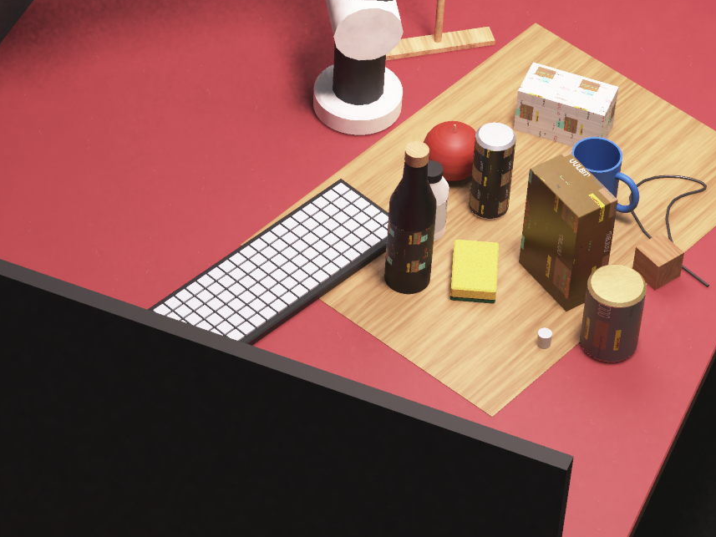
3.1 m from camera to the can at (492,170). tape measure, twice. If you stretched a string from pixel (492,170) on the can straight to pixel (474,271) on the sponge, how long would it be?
0.1 m
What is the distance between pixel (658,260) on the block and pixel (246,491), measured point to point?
0.7 m
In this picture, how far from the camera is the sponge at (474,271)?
3.1 m
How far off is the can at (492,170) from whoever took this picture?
3.1 m
